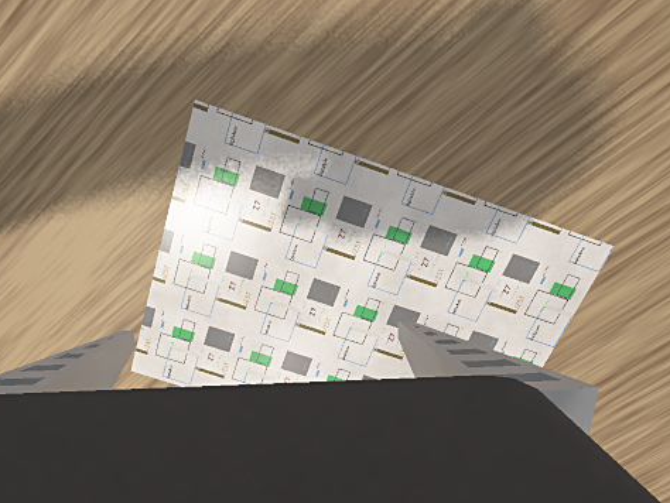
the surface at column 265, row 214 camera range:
25.5 cm
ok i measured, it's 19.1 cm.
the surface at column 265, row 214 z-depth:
19.1 cm
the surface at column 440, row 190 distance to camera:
19.3 cm
